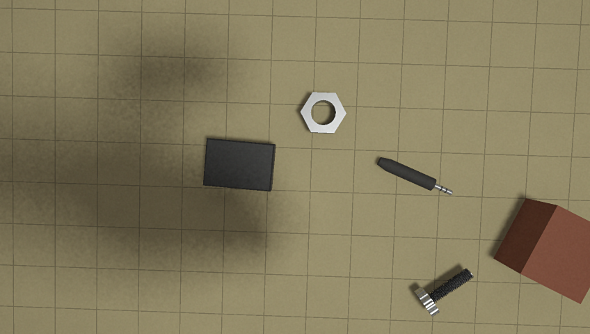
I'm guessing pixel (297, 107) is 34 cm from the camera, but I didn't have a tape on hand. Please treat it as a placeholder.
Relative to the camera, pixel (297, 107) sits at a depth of 26 cm.
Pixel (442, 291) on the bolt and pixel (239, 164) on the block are 16 cm apart.
